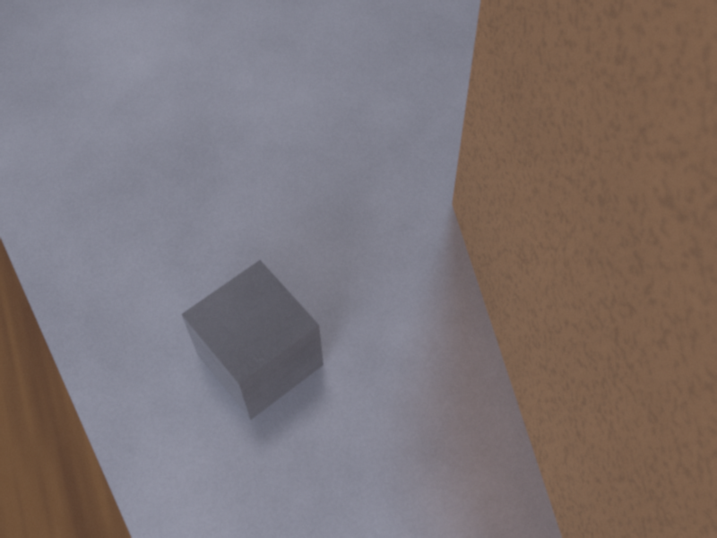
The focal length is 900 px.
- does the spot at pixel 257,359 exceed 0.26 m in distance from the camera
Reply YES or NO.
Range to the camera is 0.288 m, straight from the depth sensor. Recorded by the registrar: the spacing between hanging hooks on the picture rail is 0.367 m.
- YES
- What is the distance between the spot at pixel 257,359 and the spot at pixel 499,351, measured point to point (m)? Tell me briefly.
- I get 0.09 m.
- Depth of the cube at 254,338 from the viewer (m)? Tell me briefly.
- That's 0.292 m.
